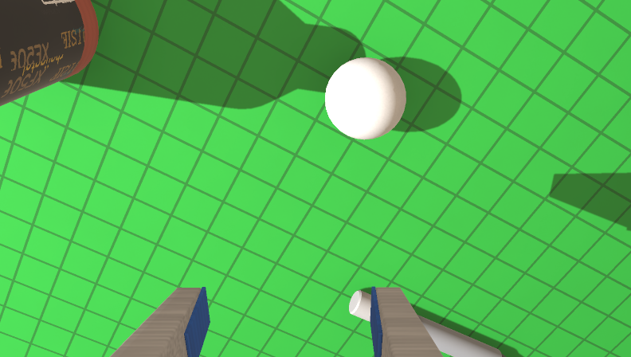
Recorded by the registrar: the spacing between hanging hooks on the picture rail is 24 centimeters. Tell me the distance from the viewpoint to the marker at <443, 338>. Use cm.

about 29.7 centimeters

